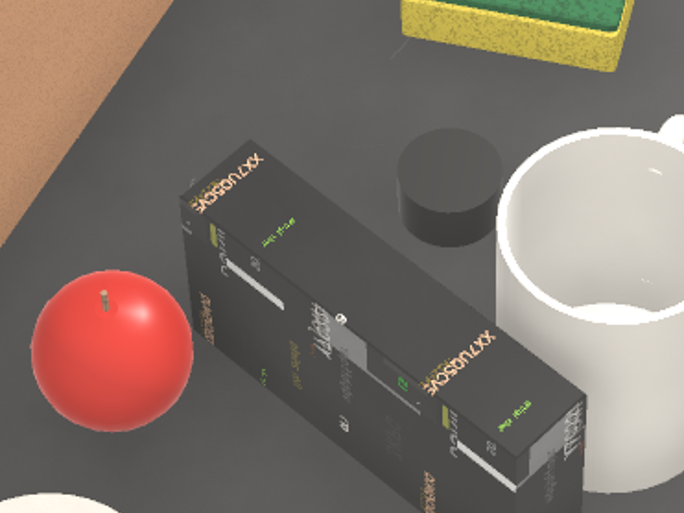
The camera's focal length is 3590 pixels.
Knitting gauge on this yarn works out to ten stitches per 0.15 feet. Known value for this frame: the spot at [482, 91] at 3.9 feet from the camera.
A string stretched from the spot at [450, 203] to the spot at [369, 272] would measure 0.3 feet.
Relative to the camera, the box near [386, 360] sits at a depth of 3.4 feet.
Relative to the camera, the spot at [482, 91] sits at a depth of 3.9 feet.
